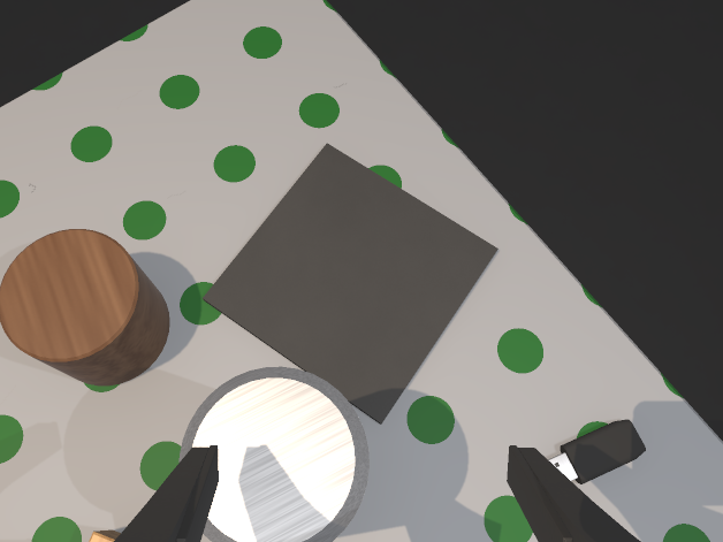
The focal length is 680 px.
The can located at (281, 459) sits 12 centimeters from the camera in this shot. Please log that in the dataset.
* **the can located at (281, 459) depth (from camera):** 12 centimeters
